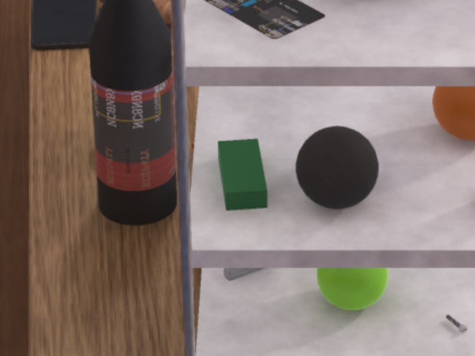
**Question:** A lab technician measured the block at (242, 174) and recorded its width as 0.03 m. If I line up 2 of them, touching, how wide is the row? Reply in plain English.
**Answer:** That comes to 0.06 m.

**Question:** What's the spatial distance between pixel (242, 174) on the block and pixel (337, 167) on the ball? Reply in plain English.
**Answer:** The distance from pixel (242, 174) on the block to pixel (337, 167) on the ball is 0.08 m.

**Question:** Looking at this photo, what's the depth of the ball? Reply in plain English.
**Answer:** The distance between the lens and the ball is 1.35 m.

